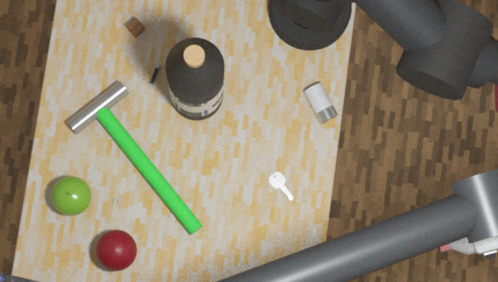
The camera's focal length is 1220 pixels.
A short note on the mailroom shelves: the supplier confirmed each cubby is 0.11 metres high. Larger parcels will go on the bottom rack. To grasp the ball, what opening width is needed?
Around 0.07 metres
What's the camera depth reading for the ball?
Around 1.94 metres
